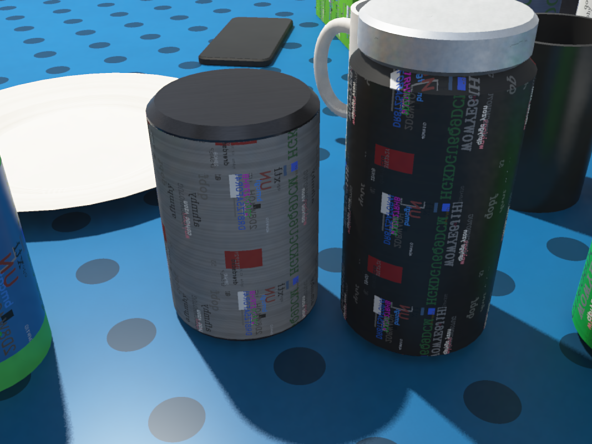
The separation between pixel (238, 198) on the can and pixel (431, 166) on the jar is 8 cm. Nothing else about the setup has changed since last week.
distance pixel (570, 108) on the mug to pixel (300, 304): 20 cm.
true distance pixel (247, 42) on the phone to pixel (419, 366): 50 cm.
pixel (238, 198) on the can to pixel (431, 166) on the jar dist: 8 cm.
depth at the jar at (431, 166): 24 cm.
